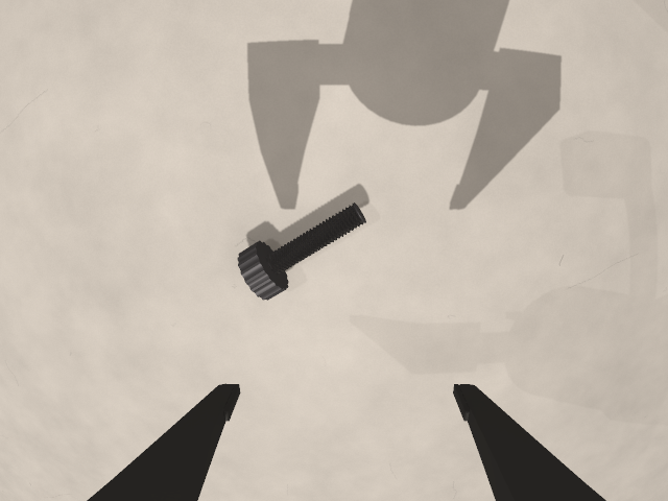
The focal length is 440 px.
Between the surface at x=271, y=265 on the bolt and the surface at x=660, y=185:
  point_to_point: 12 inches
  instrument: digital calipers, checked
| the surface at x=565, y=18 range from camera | 9.4 inches |
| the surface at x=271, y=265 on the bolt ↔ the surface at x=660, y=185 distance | 12 inches |
